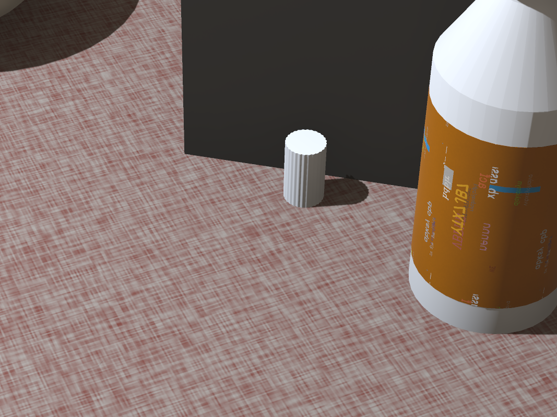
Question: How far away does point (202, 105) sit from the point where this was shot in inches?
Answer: 26.6 in

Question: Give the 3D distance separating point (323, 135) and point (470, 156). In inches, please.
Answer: 4.6 in

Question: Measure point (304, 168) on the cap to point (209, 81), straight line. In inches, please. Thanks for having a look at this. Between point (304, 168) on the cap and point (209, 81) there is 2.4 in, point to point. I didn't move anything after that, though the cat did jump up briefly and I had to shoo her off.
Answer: 2.4 in

